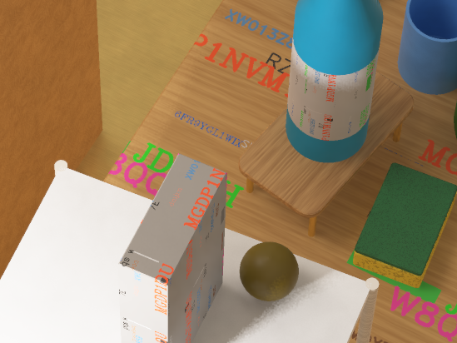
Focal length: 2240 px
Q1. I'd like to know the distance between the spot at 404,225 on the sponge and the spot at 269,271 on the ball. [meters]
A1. 0.39 meters

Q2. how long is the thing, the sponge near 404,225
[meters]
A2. 0.11 meters

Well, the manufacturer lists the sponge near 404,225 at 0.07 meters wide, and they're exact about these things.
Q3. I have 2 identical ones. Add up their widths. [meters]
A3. 0.14 meters

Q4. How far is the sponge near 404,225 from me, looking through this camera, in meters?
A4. 2.12 meters

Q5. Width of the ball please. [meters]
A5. 0.05 meters

